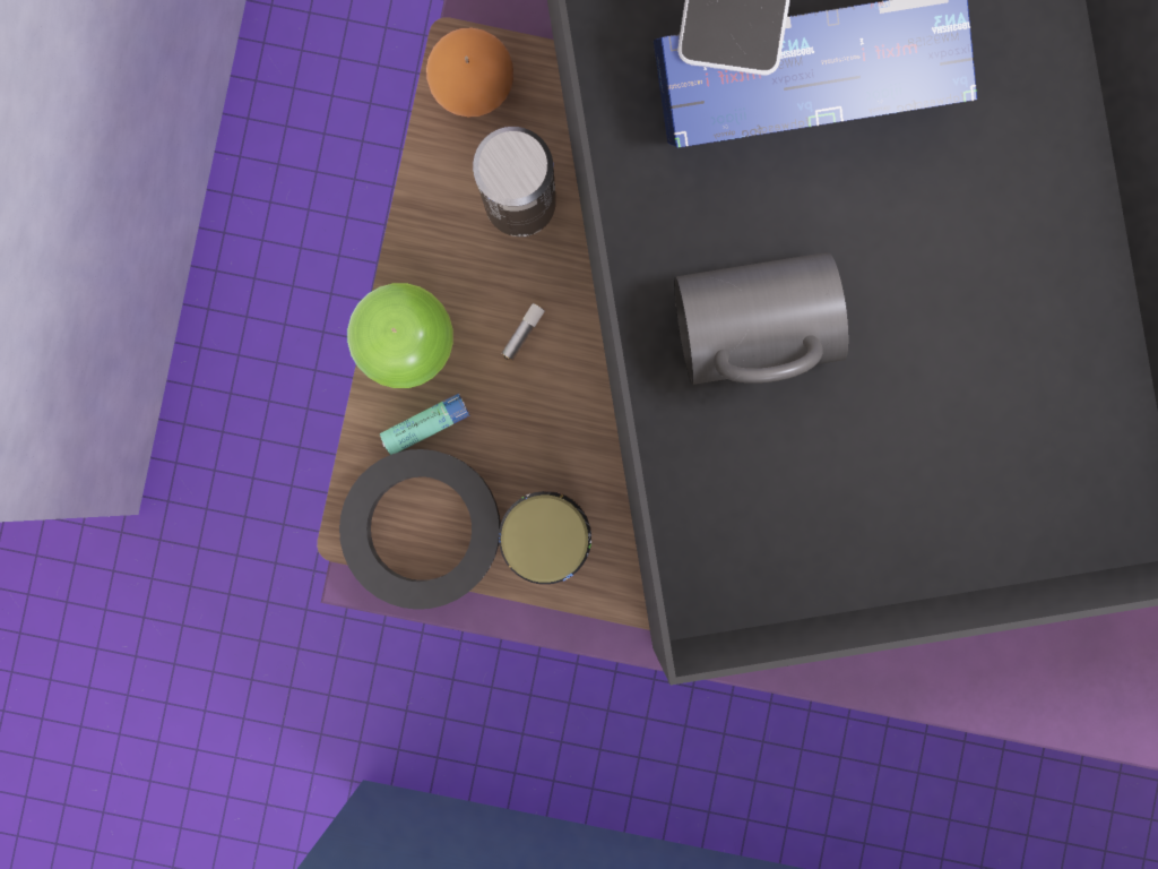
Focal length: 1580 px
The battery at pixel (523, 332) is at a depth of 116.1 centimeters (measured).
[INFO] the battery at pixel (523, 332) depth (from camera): 116.1 centimeters
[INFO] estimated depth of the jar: 105.3 centimeters
